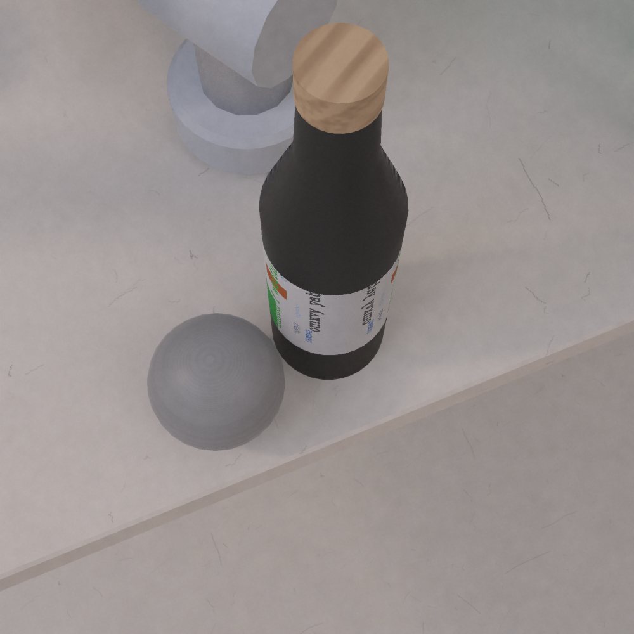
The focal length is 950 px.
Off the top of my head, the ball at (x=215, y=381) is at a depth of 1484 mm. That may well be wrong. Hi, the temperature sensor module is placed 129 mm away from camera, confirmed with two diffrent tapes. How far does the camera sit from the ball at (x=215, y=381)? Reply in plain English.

Around 431 mm.

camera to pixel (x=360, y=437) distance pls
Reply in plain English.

It's roughly 504 mm from the lens.

